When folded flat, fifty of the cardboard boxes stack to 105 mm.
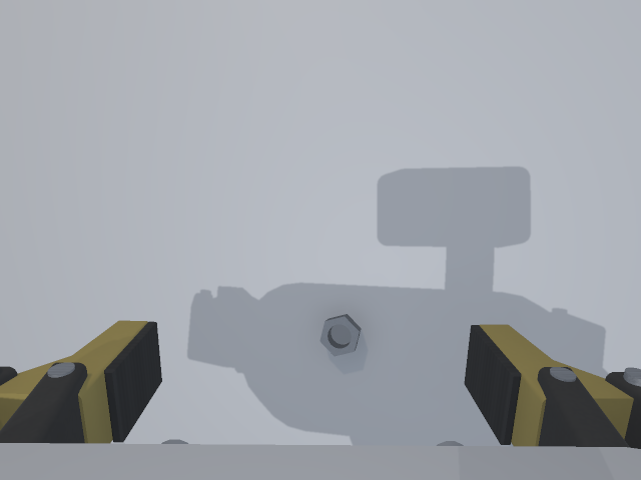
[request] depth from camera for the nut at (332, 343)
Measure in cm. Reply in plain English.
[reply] 14.7 cm or so.
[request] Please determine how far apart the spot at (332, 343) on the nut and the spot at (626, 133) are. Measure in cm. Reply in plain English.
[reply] Roughly 12.2 cm.
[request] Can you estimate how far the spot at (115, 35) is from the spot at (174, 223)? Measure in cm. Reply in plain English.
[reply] Somewhere around 8.7 cm.
